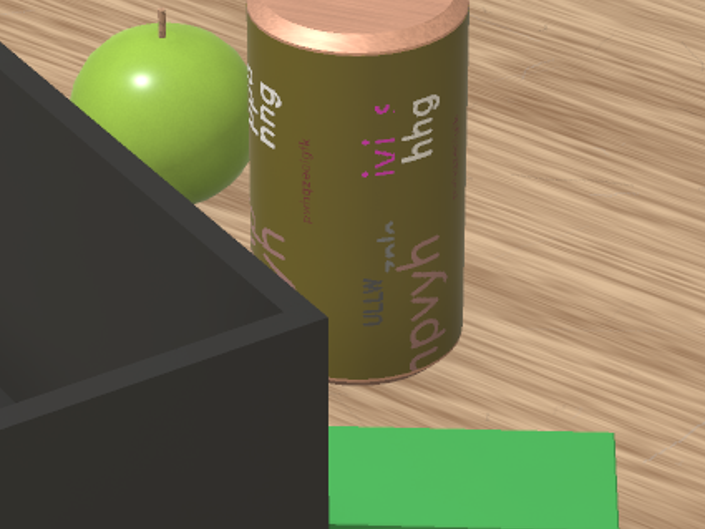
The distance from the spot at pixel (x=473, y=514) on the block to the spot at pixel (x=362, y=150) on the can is 4.7 inches.
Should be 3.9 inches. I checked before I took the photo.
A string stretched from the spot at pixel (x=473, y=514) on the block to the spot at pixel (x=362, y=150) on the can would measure 3.9 inches.
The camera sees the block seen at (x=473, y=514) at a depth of 30.6 inches.
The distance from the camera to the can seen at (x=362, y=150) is 32.4 inches.
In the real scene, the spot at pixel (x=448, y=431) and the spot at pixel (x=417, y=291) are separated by 2.1 inches, point to point.
